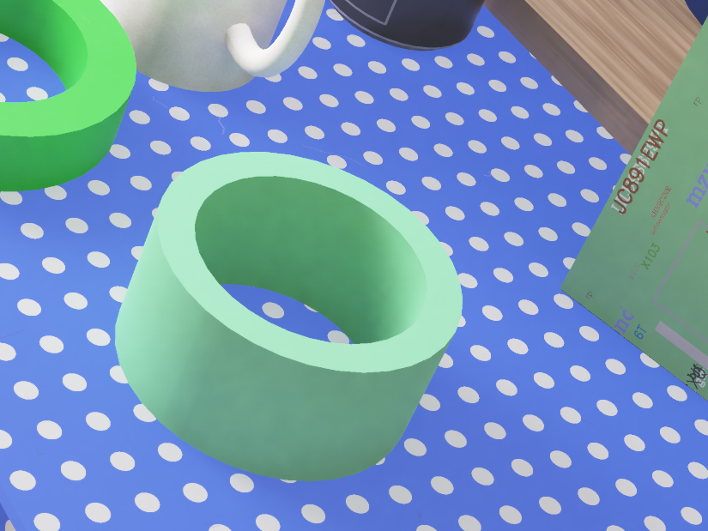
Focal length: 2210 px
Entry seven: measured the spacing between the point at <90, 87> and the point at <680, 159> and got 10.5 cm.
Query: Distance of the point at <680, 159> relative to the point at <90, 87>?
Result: 10.5 cm
